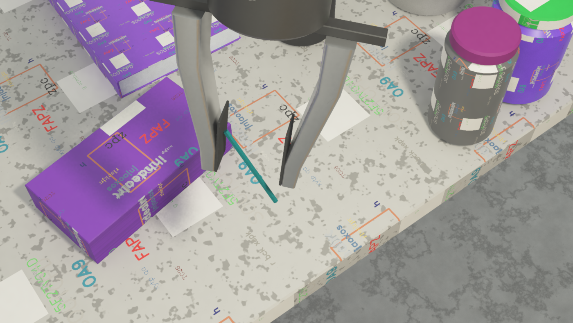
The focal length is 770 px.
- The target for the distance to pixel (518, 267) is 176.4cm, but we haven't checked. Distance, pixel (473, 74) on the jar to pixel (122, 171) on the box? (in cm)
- 32.5cm
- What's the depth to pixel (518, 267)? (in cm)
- 162.3cm
